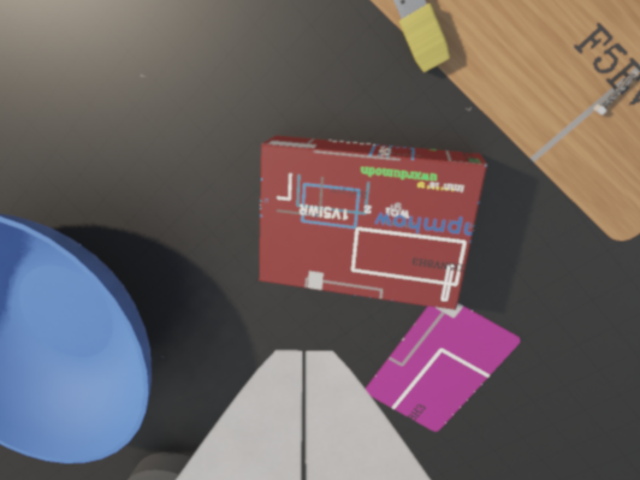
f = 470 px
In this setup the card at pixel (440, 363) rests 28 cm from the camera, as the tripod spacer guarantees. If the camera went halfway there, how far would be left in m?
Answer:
0.14 m
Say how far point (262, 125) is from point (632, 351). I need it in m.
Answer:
0.232 m
